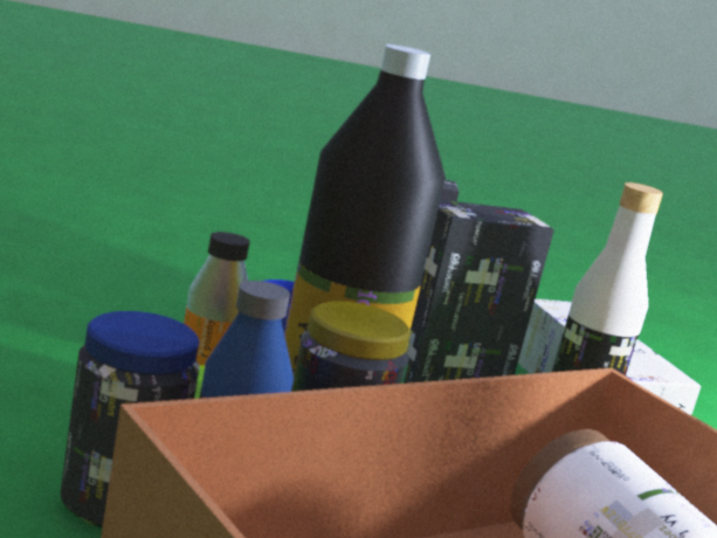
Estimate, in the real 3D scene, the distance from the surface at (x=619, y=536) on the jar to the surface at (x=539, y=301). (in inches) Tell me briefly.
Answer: Just about 20.7 inches.
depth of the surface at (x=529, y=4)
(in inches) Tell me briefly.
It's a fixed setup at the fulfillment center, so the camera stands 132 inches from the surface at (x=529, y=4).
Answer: The camera is 132 inches from the surface at (x=529, y=4).
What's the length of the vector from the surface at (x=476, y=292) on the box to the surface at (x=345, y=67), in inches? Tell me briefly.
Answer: I get 90.2 inches.
